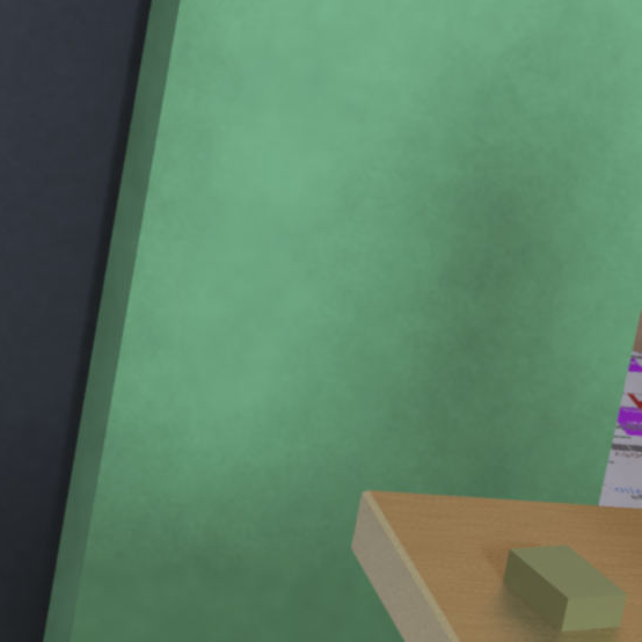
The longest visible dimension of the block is 0.05 m.
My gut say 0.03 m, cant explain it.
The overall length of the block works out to 0.05 m.
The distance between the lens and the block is 1.36 m.
